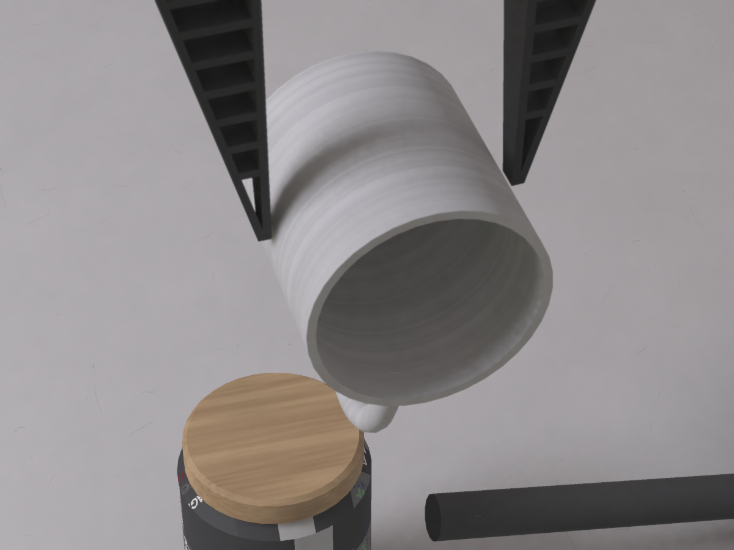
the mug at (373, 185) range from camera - 55.6 centimeters
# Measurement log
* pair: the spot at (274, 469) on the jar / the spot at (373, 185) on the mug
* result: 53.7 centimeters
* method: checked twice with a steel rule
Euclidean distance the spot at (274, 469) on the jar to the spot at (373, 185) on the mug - 53.7 centimeters
